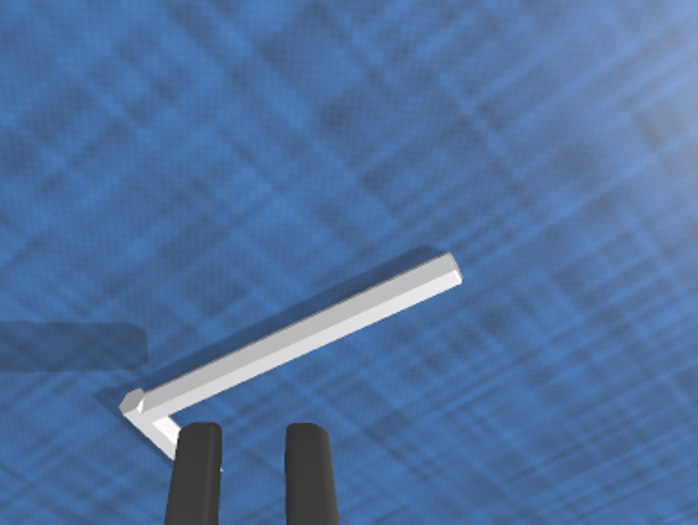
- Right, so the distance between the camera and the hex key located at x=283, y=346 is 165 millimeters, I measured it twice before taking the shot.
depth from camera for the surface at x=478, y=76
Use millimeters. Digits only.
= 139
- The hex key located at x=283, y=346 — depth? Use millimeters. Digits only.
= 165
